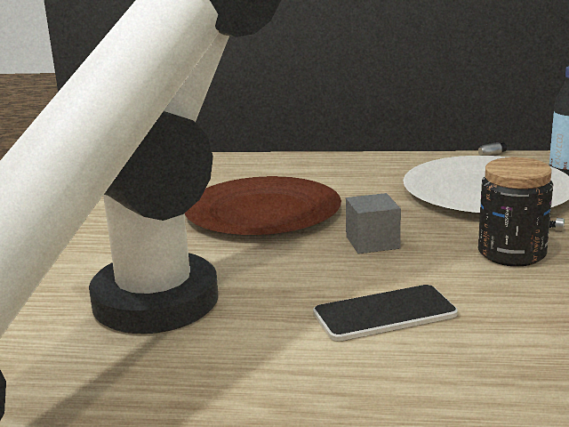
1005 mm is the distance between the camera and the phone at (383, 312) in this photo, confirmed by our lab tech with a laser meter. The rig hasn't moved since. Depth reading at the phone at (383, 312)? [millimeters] 1005 mm.
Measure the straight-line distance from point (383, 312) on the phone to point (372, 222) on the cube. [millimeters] 206 mm.
